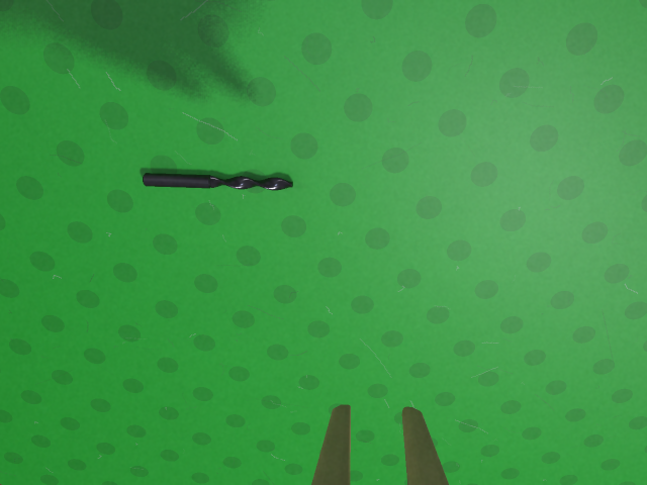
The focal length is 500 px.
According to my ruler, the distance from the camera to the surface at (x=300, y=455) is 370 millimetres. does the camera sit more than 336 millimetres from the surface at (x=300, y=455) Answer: yes
